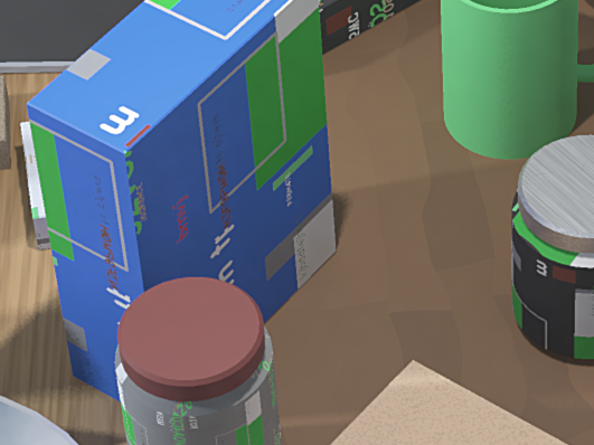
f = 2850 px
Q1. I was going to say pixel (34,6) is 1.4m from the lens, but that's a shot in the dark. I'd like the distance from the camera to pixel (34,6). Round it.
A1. 1.7m

